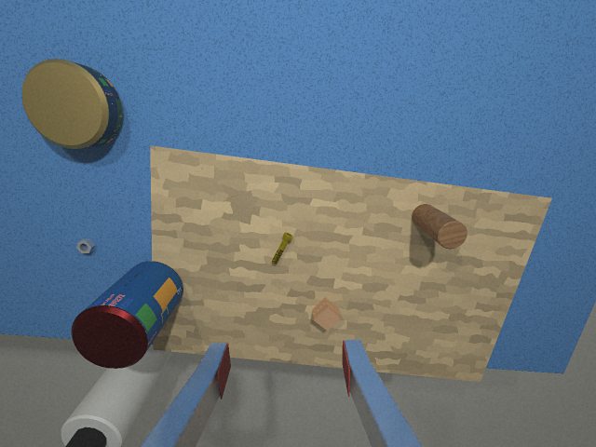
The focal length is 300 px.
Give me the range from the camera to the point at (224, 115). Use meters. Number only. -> 0.34
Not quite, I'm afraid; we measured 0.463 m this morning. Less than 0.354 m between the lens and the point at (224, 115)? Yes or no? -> No
